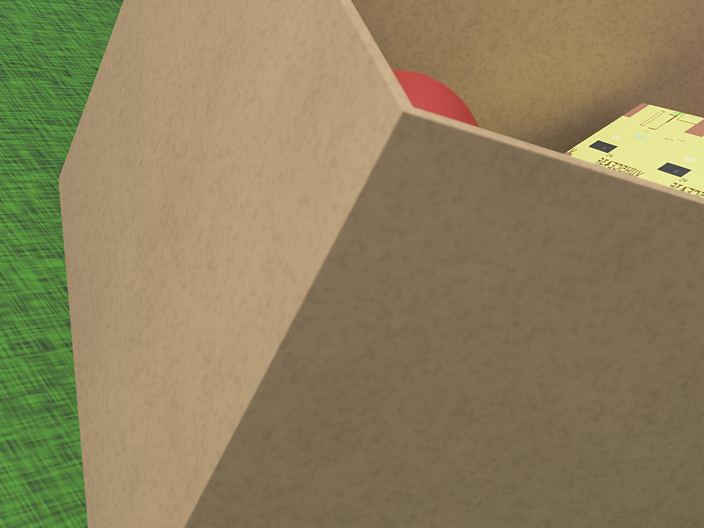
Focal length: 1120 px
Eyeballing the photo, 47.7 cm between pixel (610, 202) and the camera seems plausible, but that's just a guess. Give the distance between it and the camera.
29 cm.

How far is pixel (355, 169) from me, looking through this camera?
27.2 cm.

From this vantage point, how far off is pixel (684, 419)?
35.3 cm.

